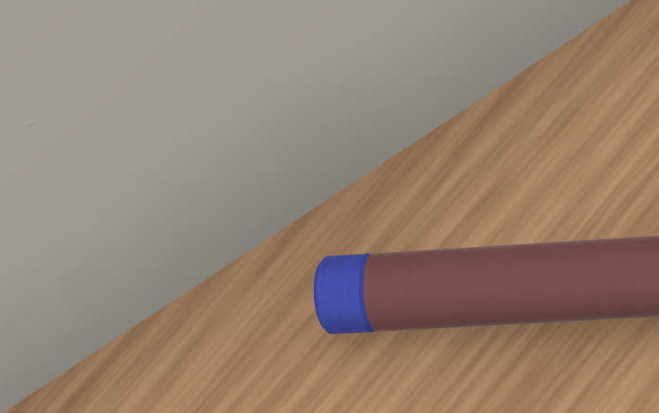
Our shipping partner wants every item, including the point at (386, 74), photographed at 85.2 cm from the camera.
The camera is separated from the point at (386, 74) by 56.3 cm.
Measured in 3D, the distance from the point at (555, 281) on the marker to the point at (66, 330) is 10.2 cm.
